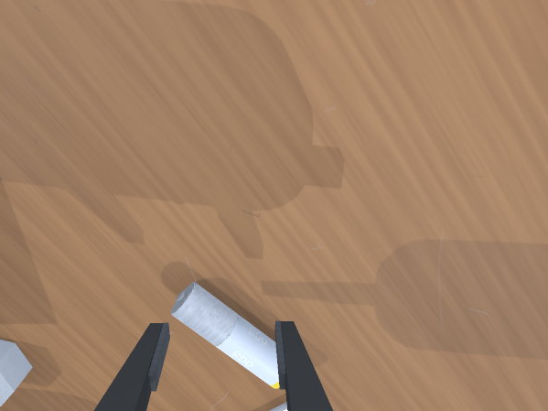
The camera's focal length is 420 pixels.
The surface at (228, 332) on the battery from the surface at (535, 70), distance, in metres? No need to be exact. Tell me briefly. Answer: They're about 0.12 m apart.
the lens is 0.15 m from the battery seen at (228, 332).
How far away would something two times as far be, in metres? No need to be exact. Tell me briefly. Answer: That would be 0.3 m.
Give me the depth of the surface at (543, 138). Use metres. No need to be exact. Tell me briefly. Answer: 0.12 m from the camera.
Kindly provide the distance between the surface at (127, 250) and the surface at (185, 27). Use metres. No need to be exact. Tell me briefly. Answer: Straight line: 0.08 m.
